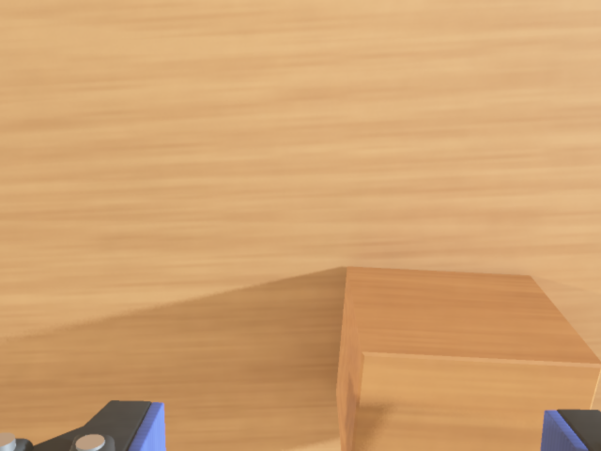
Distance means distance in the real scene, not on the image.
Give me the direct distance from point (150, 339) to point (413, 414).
8.5 cm
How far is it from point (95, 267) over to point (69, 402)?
4.9 cm
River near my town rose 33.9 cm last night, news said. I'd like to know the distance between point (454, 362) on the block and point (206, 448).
10.2 cm
